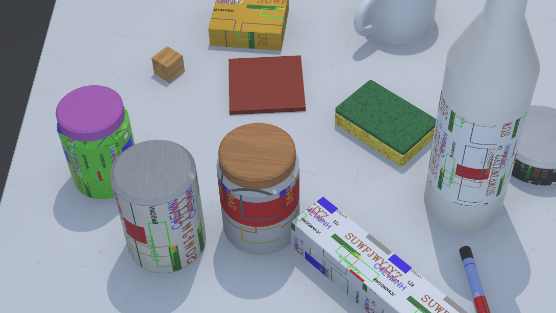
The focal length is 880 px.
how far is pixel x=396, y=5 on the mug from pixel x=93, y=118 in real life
approx. 368 mm
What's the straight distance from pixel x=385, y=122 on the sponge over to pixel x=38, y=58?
approx. 1496 mm
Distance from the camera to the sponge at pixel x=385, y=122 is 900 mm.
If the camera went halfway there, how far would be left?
450 mm
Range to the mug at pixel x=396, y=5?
approx. 972 mm
